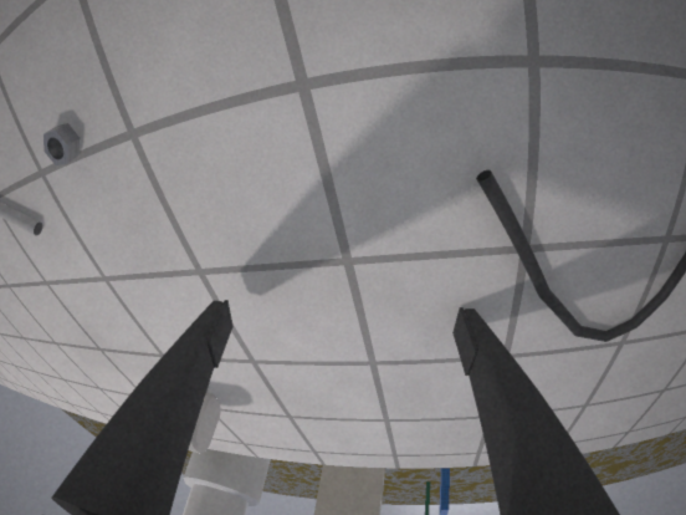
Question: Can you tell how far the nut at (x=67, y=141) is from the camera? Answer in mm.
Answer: Approximately 94 mm.

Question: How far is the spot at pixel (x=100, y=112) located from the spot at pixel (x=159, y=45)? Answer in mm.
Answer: Around 33 mm, point to point.

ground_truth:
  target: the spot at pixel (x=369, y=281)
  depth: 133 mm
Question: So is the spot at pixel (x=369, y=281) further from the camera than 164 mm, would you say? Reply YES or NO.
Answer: NO.

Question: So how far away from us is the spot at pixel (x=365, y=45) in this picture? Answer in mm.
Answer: Depth: 82 mm.

